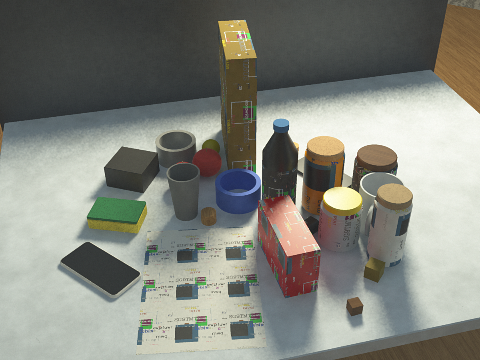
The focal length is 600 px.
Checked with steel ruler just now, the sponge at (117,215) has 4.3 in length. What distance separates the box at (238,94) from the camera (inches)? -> 47.8
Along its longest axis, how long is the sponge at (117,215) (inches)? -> 4.3
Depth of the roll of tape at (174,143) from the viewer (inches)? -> 55.6
